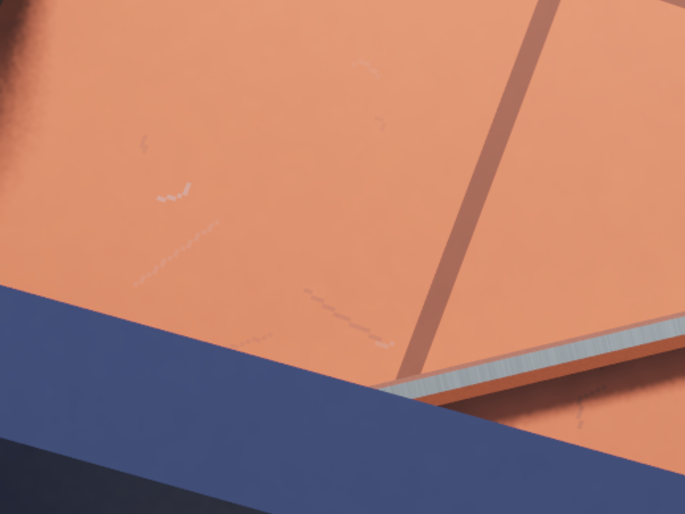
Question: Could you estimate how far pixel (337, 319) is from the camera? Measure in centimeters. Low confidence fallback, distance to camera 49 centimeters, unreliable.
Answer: It's roughly 65 centimeters from the lens.

